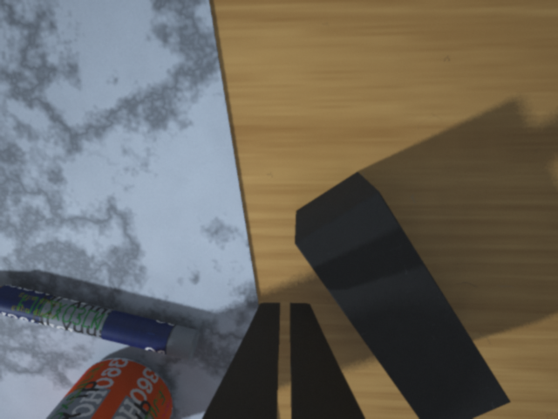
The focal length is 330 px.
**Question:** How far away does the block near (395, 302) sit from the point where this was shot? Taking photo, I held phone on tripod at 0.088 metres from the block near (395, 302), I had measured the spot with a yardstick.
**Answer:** From what you told me, 0.088 metres.

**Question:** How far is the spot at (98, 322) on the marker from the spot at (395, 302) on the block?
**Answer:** Straight line: 0.104 metres.

